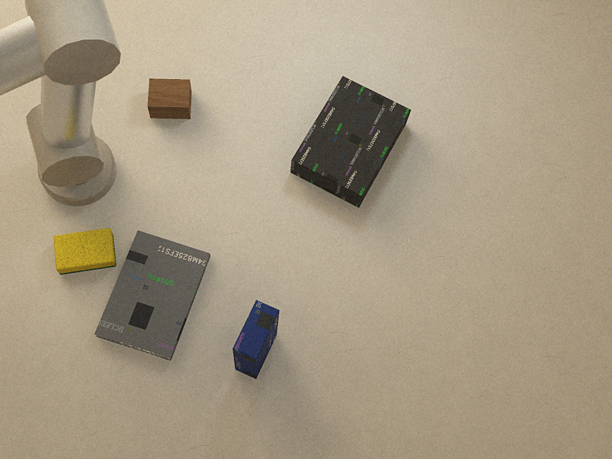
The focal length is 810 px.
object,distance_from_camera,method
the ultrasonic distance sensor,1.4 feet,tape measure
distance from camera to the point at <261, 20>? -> approximately 5.6 feet
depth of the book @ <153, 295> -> approximately 4.8 feet
